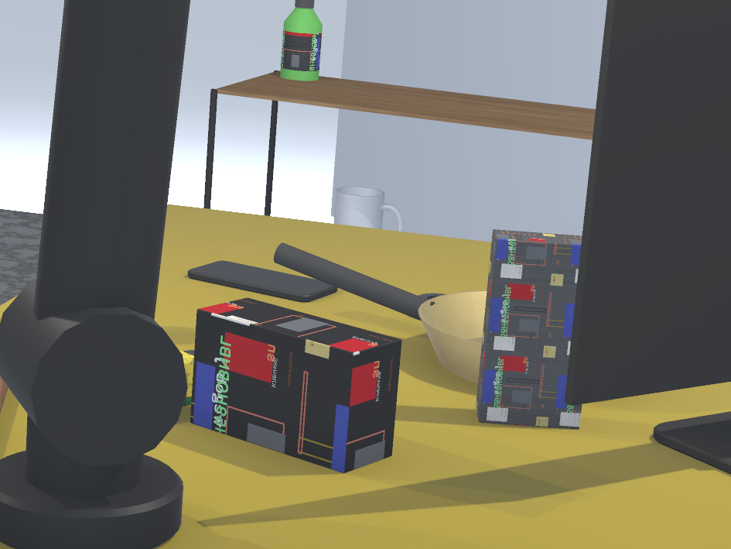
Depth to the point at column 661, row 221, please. Around 1.44 m.
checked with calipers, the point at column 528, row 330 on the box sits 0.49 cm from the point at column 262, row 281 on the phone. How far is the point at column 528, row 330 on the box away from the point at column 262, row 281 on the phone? 0.49 cm can't be right. It looks like about 0.49 m.
